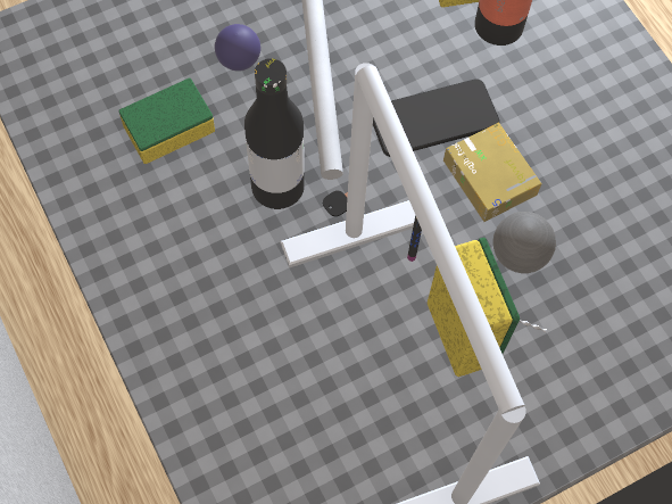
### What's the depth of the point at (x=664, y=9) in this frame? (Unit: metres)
2.268 metres

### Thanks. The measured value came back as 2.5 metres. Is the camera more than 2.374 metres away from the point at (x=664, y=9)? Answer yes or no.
yes

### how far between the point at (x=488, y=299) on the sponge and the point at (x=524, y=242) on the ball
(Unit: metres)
0.345 metres

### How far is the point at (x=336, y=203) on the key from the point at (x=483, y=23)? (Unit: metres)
0.316 metres

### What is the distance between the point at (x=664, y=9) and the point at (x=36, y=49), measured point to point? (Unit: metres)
1.584 metres

